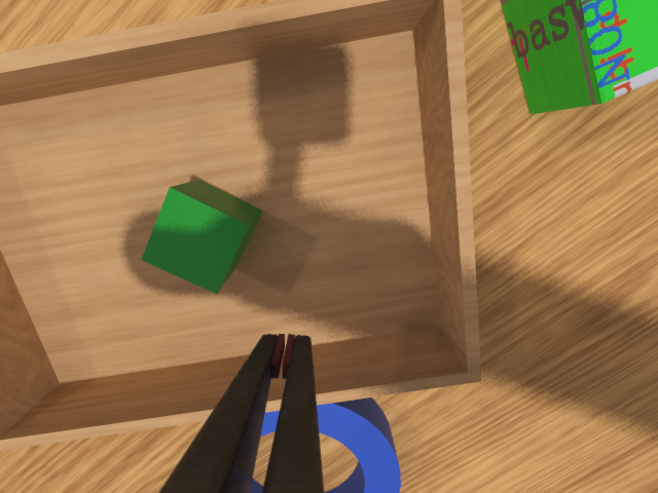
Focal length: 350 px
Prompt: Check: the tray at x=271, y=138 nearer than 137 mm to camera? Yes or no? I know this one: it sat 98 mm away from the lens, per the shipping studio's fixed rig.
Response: Yes.

